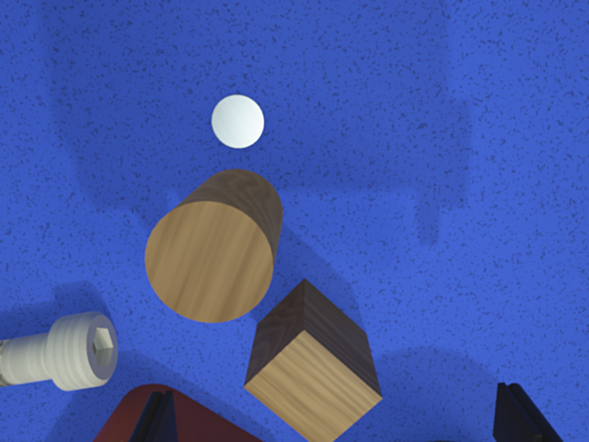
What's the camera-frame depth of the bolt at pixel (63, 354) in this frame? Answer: ~19cm
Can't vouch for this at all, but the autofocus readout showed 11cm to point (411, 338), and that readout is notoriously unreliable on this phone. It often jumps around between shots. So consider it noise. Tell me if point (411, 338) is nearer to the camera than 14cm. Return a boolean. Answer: false
